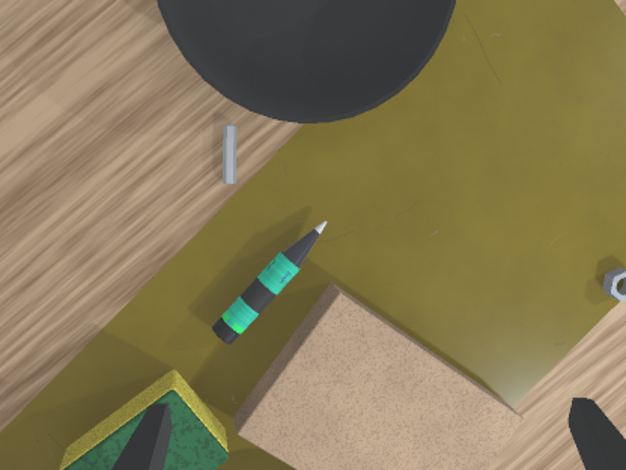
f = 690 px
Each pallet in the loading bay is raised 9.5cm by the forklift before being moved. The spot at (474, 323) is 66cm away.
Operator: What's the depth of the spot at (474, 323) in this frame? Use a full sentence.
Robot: The distance between the lens and the spot at (474, 323) is 66cm.
